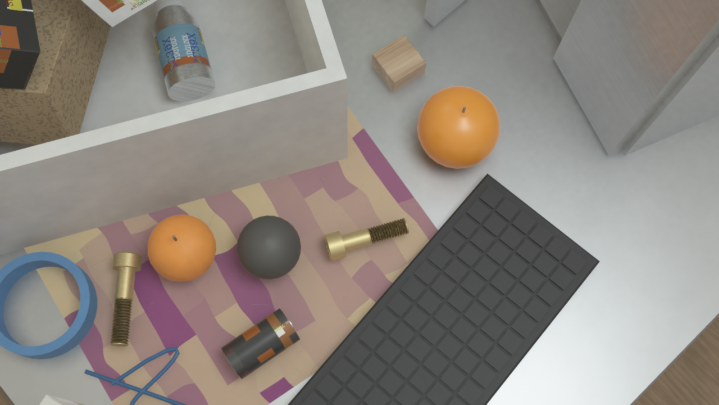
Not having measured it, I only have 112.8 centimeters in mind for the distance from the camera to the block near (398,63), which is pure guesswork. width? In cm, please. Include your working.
Depth: about 81.4 cm
Opposite edges: (380, 75), (417, 51)
Apparent size = sqrt((417 - 380)^2 + (75 - 51)^2) = 44 px
Focal length: about 840 px
Real size = depth * apparent size / focal length = 81.4 * 44 / 840 = 4.3 cm
